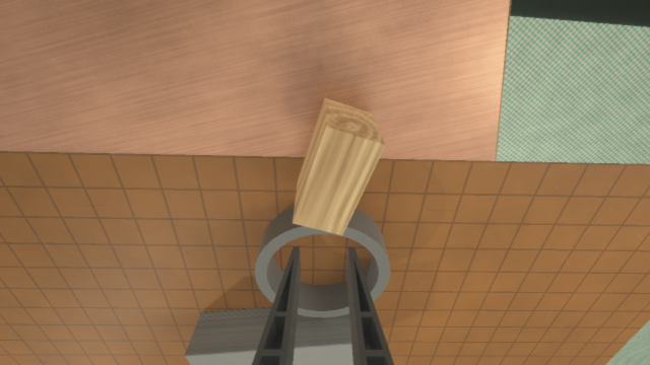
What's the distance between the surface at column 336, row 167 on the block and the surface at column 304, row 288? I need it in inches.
5.4 inches
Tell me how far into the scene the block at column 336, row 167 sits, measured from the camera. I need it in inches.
5.3 inches
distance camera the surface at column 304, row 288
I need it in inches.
9.3 inches
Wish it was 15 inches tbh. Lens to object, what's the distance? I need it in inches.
9.3 inches
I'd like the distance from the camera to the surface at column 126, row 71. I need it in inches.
6.1 inches
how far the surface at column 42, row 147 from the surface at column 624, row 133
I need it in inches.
61.2 inches
